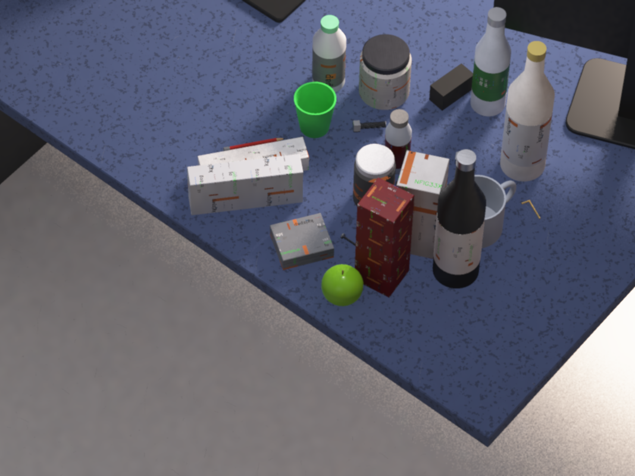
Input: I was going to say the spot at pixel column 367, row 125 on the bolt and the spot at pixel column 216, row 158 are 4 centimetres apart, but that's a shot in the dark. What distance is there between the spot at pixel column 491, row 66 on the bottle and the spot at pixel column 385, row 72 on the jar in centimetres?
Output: 18 centimetres
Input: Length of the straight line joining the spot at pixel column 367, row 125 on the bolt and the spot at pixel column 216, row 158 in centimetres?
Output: 27 centimetres
